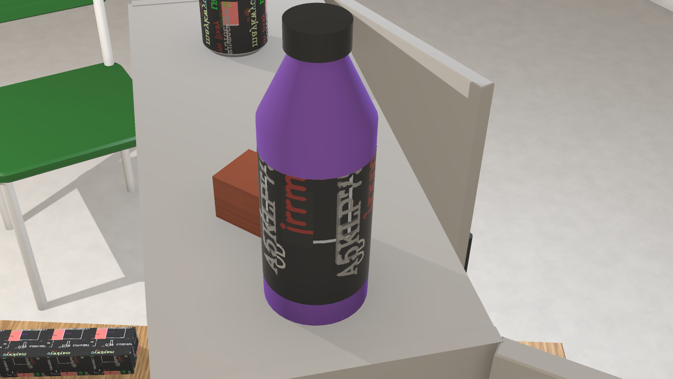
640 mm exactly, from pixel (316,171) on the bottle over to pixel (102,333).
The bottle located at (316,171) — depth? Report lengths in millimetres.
289 mm
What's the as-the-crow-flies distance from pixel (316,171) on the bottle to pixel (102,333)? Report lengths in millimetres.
640 mm
